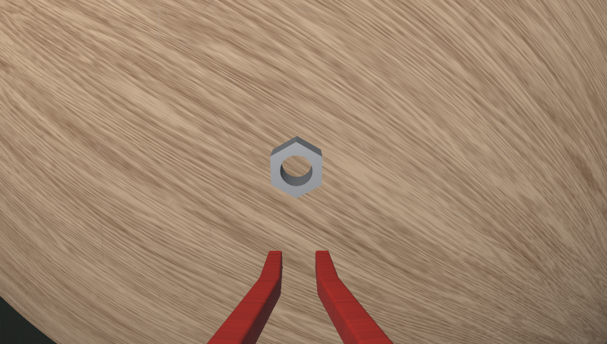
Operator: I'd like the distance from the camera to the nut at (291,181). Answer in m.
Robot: That's 0.195 meters.
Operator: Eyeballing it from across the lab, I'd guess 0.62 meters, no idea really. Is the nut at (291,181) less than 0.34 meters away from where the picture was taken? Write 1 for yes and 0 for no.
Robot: 1
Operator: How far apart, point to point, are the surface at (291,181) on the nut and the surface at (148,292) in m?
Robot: 0.184 meters or so.
